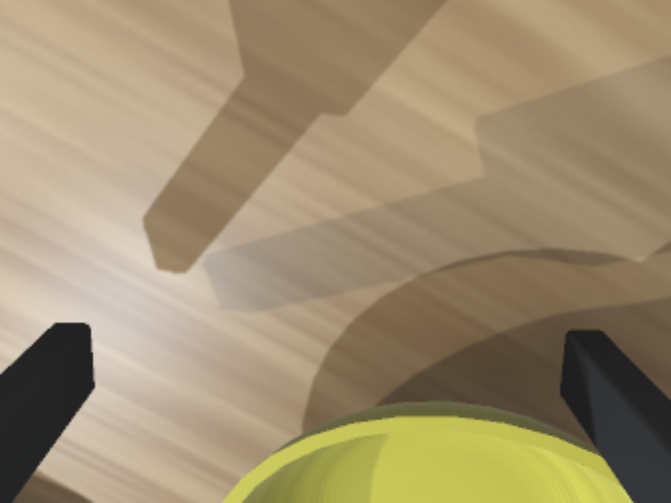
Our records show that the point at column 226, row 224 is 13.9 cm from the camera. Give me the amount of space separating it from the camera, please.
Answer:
No need to estimate: it's 13.9 cm.
